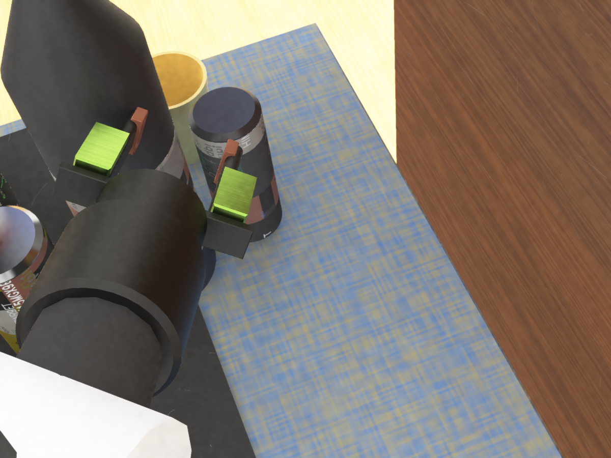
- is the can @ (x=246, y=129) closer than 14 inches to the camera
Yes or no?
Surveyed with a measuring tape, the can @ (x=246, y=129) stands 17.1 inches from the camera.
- no
